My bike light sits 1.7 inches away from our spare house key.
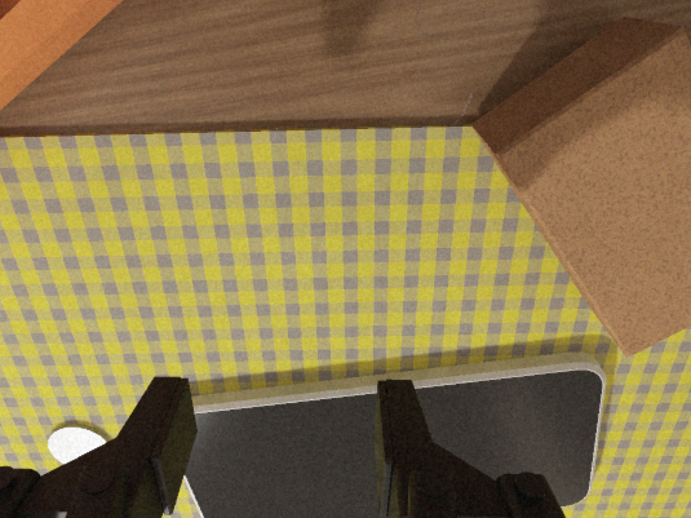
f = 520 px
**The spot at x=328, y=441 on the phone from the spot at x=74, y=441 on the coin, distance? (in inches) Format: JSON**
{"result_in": 3.7}

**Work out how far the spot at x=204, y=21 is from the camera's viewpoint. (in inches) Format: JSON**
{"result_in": 4.9}

